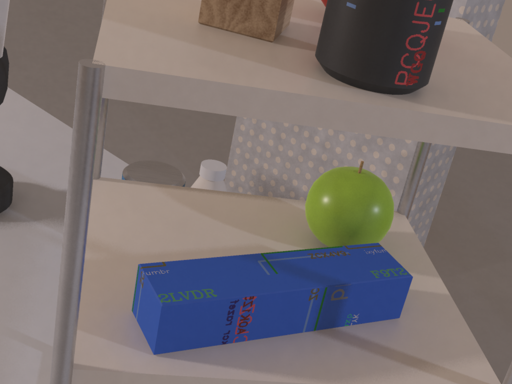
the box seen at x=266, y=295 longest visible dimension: 196 millimetres
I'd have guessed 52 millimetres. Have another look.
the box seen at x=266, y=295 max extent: 196 millimetres
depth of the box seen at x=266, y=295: 496 millimetres
